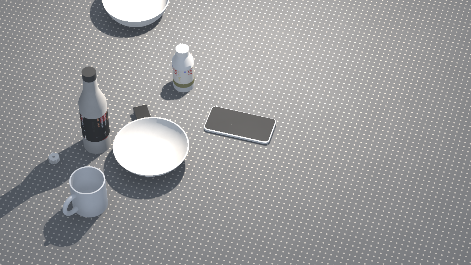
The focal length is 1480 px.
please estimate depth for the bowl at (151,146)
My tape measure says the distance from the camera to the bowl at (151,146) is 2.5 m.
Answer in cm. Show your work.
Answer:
Distance = 250.0 cm (as stated)
Answer: 250.0 cm
